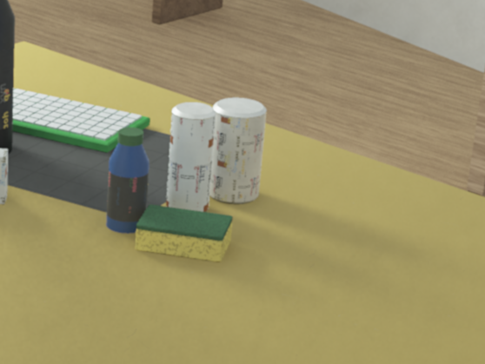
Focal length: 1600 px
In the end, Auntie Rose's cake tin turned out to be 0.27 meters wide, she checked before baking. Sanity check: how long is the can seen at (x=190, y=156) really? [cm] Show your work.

Distance: about 195.5 cm
Endpoints: (186, 208), (194, 102)
Size in the image = sqrt((194 - 186)^2 + (208 - 102)^2) = 106 px
True size = distance * size in the image / focal length = 195.5 * 106 / 1600 = 13.0 cm
